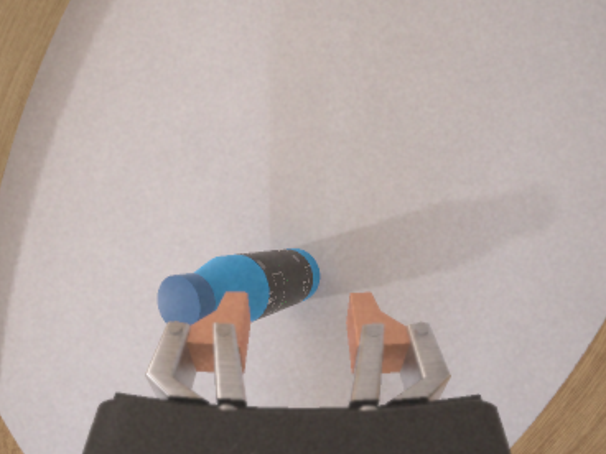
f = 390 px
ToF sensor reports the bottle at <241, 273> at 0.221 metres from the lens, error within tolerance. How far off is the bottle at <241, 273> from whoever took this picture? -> 0.221 metres
